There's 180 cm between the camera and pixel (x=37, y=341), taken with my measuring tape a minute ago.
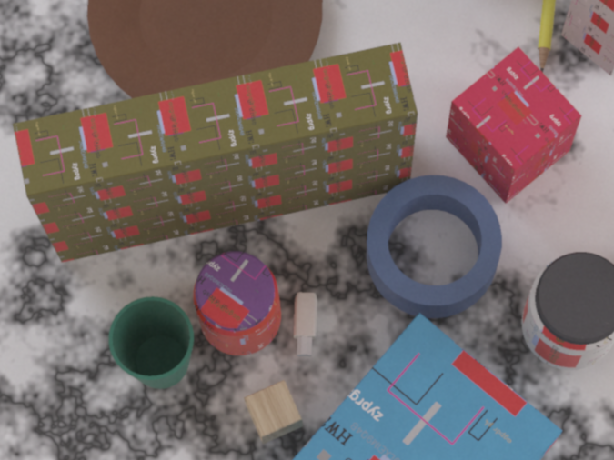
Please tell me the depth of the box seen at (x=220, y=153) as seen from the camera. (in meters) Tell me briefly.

The depth of the box seen at (x=220, y=153) is 1.62 meters.

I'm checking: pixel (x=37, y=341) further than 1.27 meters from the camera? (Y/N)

Y.

